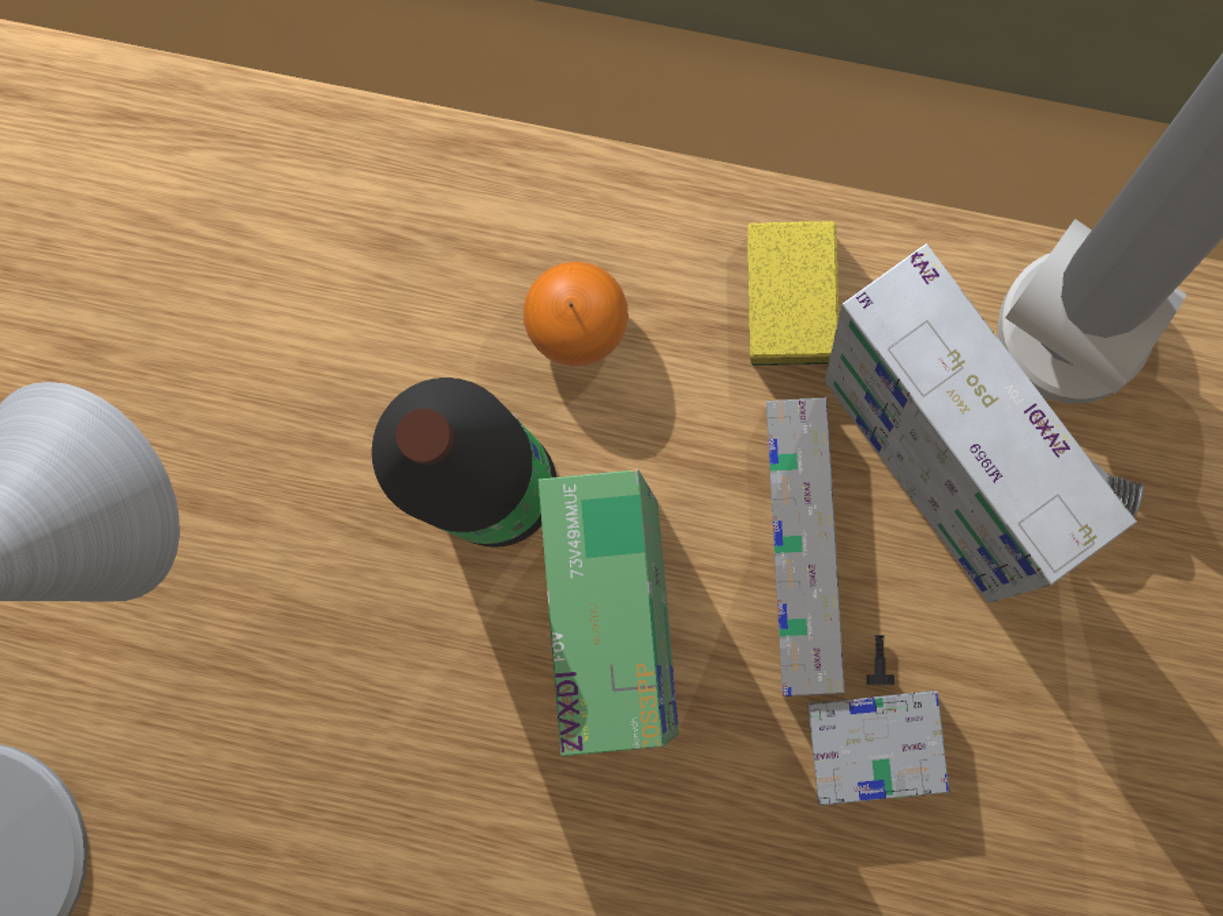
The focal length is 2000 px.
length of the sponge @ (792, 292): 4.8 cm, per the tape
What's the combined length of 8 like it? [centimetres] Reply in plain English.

Going by the figure you gave, it's 38.4 cm.

